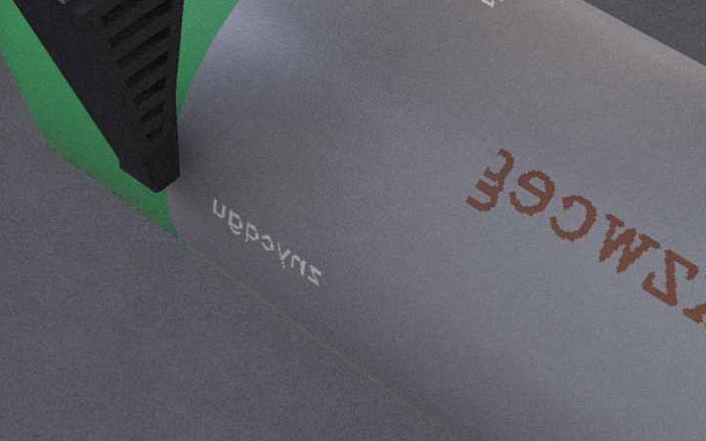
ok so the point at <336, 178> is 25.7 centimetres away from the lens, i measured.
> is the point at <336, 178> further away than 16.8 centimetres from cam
yes
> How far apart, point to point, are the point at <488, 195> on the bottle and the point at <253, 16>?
5.4 centimetres
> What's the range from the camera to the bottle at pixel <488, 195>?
24.5 centimetres
